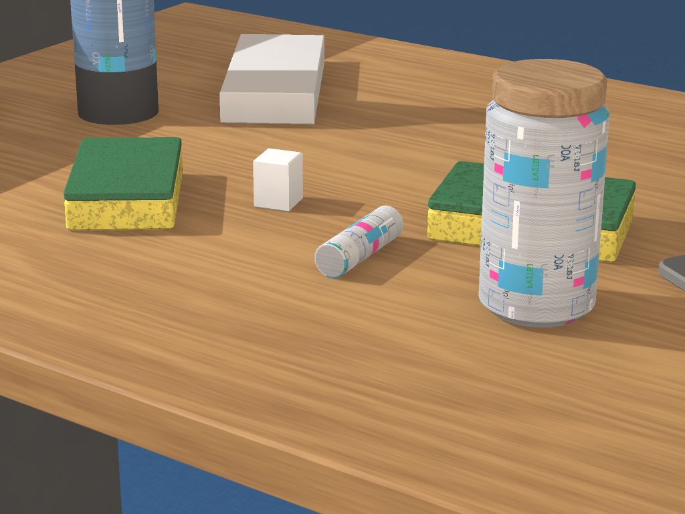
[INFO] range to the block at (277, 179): 0.99 m
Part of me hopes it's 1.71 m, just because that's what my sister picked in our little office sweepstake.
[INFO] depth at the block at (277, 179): 0.99 m
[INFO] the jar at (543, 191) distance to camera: 0.81 m
